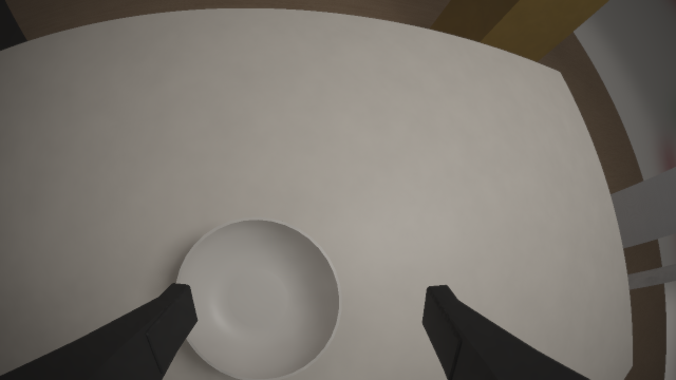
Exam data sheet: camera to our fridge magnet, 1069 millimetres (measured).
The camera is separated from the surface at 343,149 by 389 millimetres.
